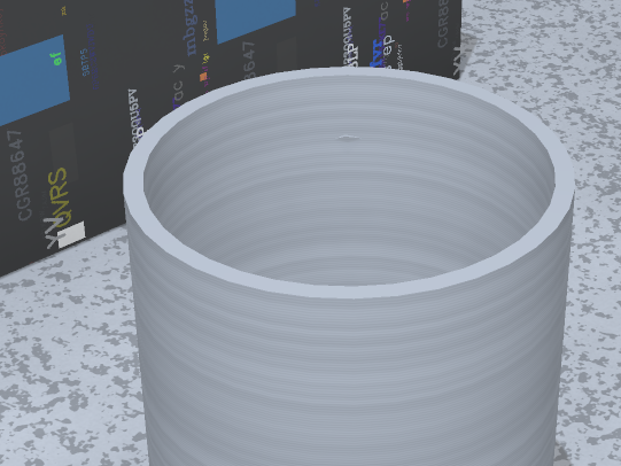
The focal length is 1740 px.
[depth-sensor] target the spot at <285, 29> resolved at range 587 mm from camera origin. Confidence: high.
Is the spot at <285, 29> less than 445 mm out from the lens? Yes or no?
No.
